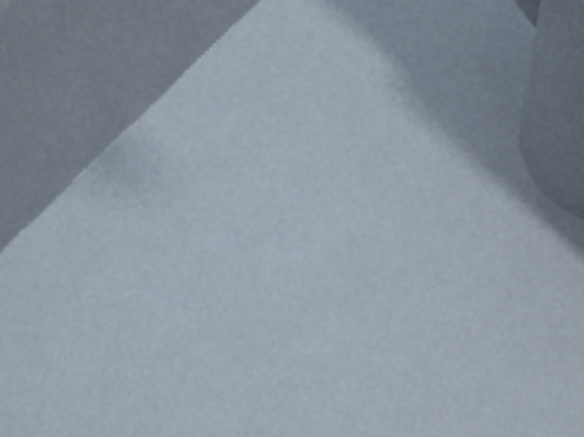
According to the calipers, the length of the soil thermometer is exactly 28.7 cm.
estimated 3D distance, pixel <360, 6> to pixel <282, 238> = 10.3 cm
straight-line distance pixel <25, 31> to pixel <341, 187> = 41.1 cm
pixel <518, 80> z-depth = 29.9 cm
